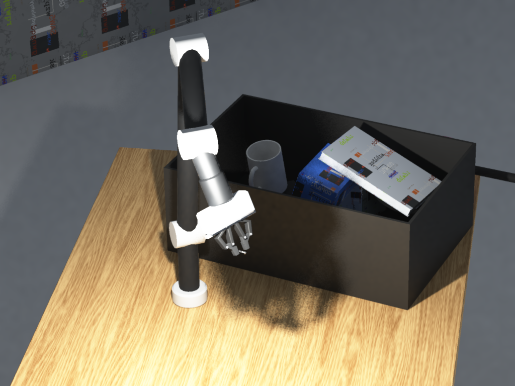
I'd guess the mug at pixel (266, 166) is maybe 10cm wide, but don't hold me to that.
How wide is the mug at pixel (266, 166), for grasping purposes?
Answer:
8cm
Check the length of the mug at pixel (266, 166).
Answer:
12cm
